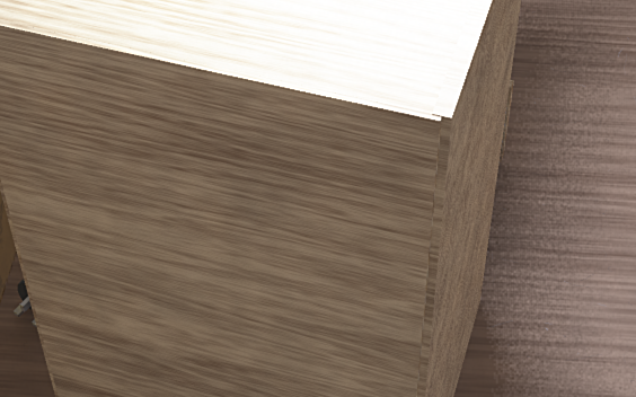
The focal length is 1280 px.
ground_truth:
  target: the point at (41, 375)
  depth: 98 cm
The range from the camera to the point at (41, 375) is 98 cm.
